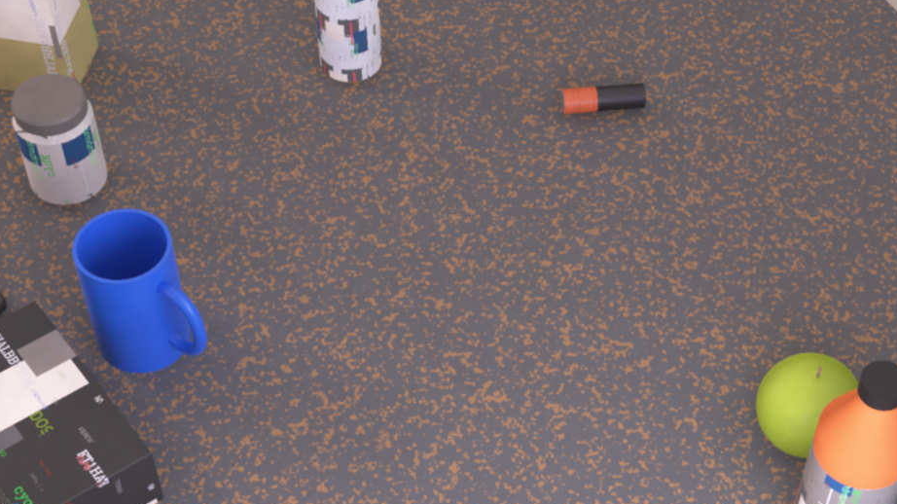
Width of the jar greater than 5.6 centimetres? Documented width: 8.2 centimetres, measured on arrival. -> Yes.
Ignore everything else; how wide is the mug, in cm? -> 9.5 centimetres.
